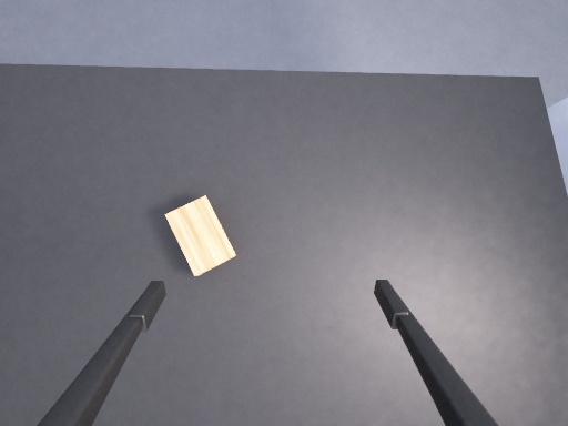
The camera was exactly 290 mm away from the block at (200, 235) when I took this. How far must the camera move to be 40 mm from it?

250 mm.

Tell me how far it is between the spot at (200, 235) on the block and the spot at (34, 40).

~1487 mm.

